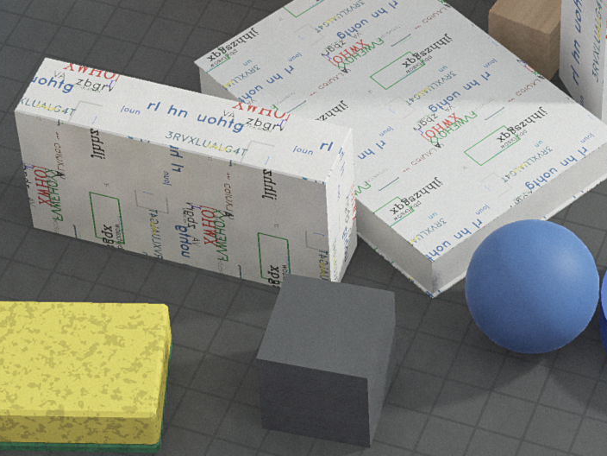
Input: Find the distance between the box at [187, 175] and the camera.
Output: 140 cm
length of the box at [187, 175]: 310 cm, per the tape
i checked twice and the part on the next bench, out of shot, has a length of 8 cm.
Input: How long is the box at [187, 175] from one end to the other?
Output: That 310 cm doesn't fit this picture. I'd estimate 17 cm.
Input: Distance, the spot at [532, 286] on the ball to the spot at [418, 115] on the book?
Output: 16 cm
